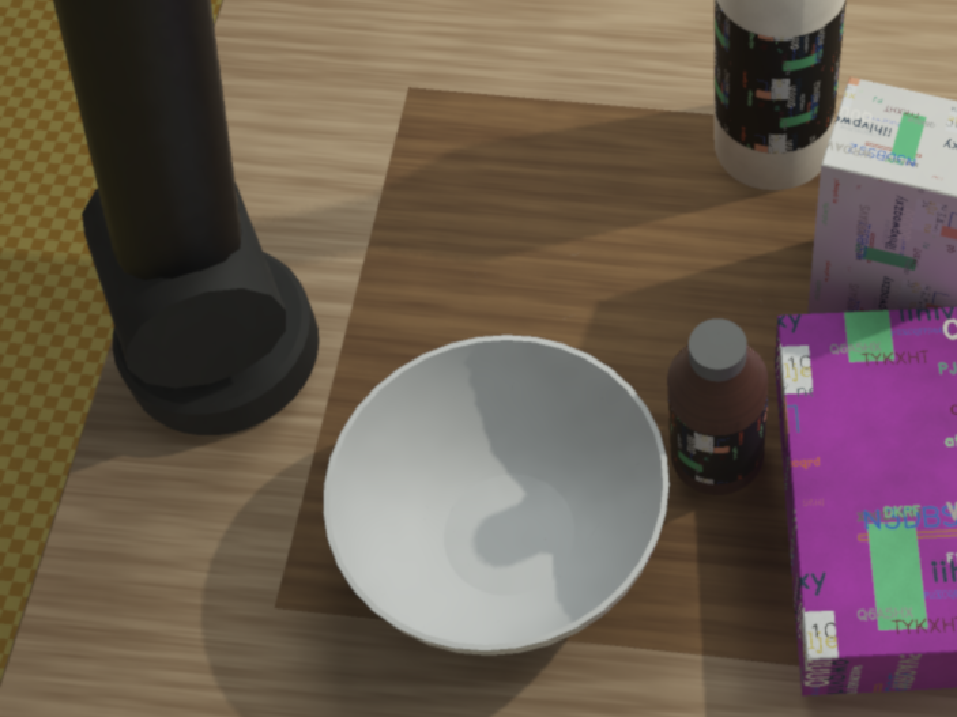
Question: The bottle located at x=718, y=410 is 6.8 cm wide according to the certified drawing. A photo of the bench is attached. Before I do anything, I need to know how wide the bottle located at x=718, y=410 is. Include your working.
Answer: Physical size ≈ 6.8 cm (as stated)
Answer: 6.8 cm
